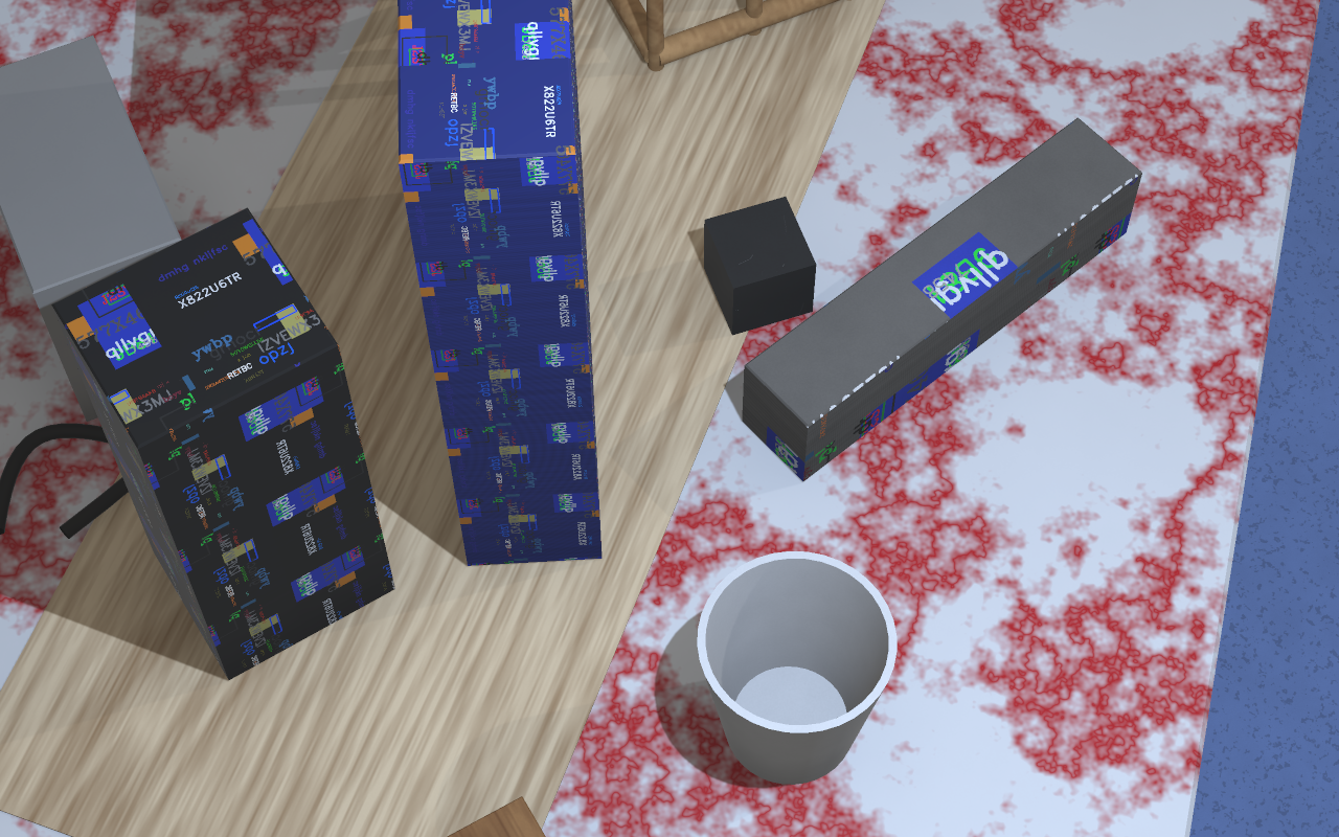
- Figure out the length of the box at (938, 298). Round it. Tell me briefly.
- Along its longest axis, the box at (938, 298) measures 20 centimeters.
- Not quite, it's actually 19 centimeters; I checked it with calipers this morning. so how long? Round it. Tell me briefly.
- The span of the box at (938, 298) along its longest direction is 19 centimeters.
